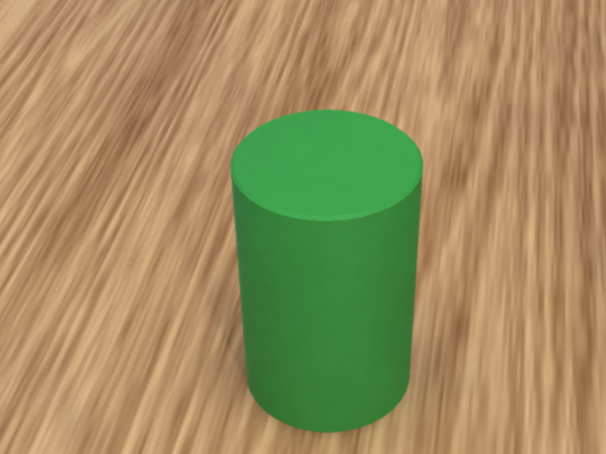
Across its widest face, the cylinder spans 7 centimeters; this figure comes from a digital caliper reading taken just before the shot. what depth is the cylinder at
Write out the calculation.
Physical span ≈ 7.0 cm (from the question)
Opposite edges: (238, 271), (415, 271)
Apparent span = 415 - 238 = 177 px
Focal length ≈ 1090 px
Distance from the camera = focal length · physical span / apparent span = 1090 · 7.0 / 177 = 43.1 cm
